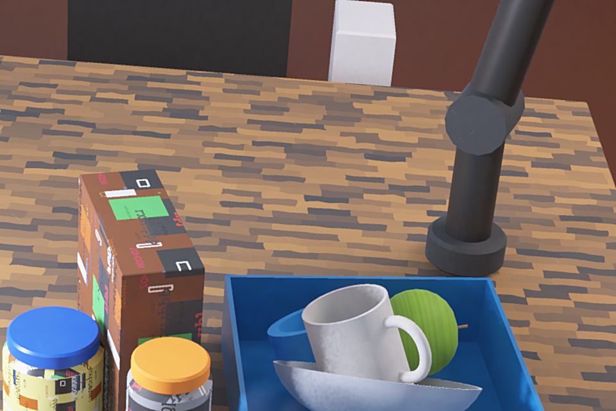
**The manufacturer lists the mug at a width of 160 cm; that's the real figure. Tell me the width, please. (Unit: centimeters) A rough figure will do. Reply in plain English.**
About 11 cm, going by the photo. Is 160 cm a typo?

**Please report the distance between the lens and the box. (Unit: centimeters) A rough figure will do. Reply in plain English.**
127 cm, roughly.

